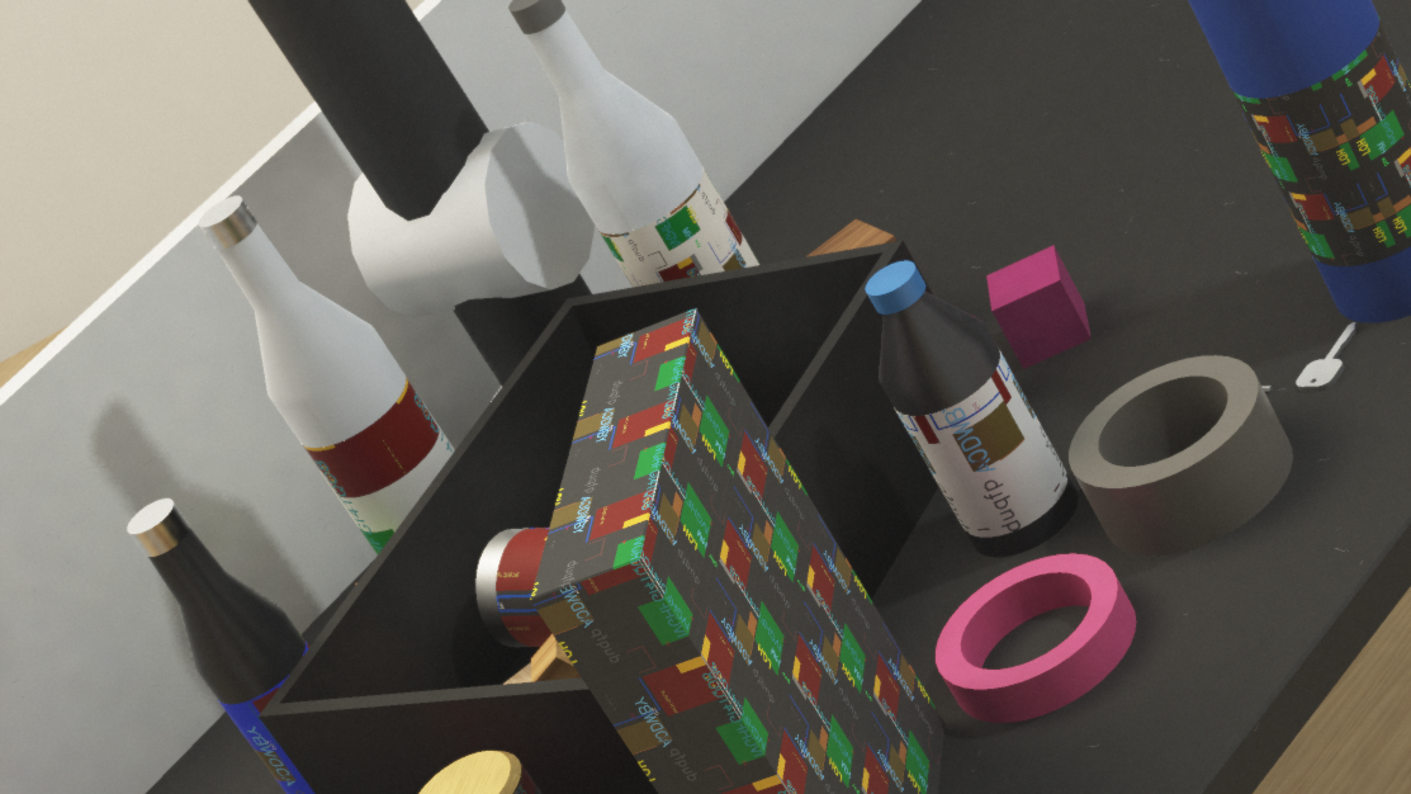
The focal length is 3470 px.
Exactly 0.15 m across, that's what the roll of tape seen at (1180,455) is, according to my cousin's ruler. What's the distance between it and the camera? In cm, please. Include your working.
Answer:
True size: about 15.0 cm (given)
Endpoints: (1089, 502), (1273, 410)
Size in pixels = sqrt((1273 - 1089)^2 + (502 - 410)^2) = 206 px
Distance = focal length * true size / size in pixels = 3470 * 15.0 / 206 = 252.7 cm
